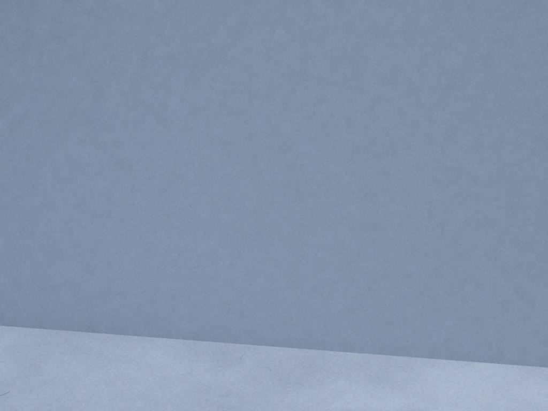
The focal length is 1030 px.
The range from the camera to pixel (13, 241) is 357 millimeters.
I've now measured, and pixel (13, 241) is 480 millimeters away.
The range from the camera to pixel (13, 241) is 480 millimeters.
